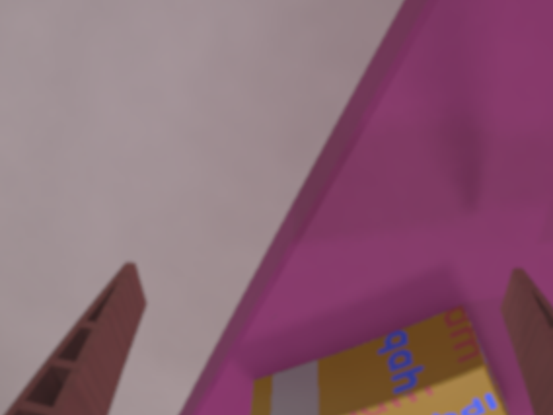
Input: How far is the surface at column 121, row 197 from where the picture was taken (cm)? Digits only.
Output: 115.7
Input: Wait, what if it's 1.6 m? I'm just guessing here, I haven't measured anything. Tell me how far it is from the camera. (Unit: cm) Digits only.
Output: 115.7
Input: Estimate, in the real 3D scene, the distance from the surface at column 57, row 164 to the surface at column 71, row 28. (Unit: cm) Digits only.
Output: 34.5
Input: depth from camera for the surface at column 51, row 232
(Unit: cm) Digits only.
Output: 123.4
